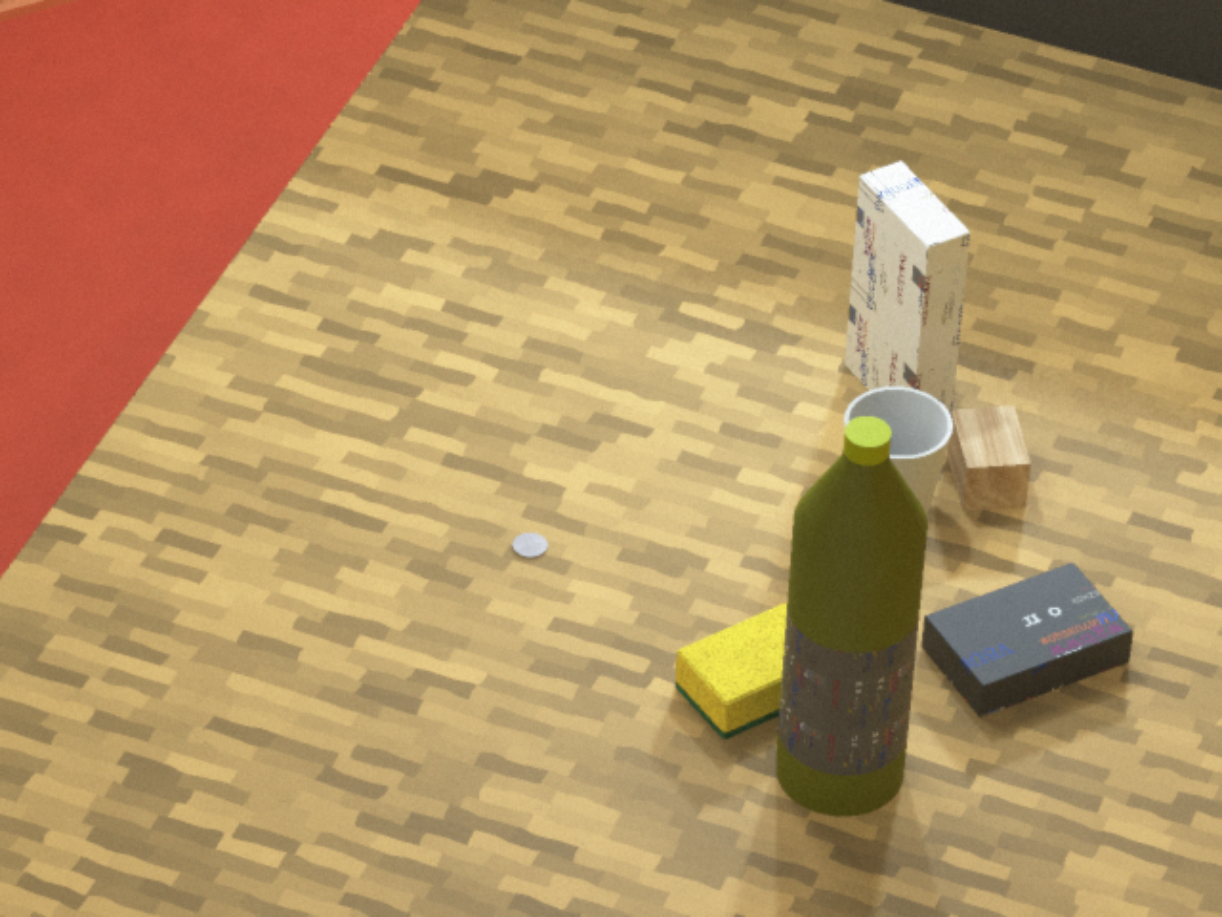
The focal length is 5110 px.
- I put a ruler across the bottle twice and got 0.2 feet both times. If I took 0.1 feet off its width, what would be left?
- 0.1 feet
